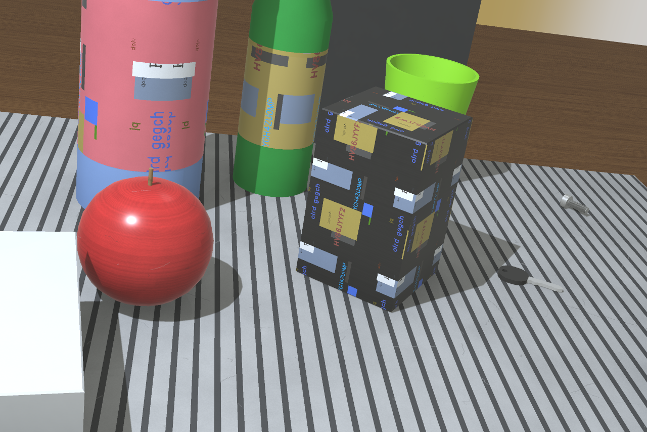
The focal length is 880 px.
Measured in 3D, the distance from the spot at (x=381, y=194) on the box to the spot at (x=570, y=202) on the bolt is 27.5 centimetres.
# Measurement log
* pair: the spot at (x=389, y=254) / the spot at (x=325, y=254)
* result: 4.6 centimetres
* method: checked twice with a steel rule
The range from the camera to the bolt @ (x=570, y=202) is 73.9 centimetres.
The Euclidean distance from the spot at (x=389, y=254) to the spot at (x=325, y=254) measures 4.6 centimetres.
